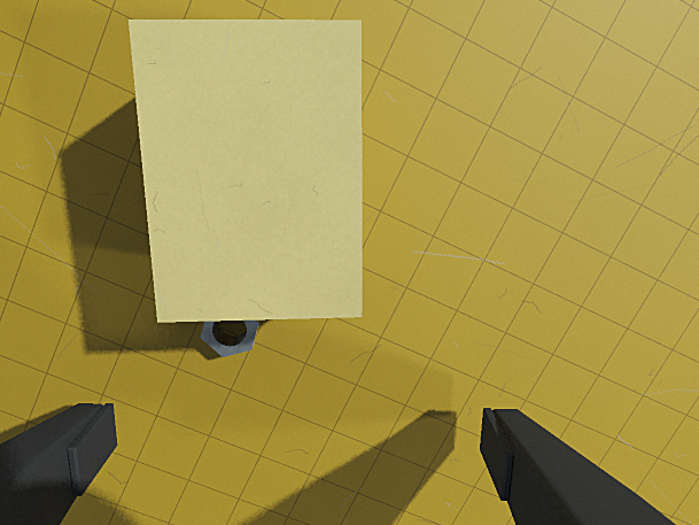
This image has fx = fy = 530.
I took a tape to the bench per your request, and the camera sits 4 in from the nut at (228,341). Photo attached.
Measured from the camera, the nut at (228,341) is 4 in away.
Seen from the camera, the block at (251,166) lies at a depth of 2.6 in.
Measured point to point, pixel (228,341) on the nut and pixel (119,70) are 2.1 in apart.
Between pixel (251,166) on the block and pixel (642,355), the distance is 3.6 in.
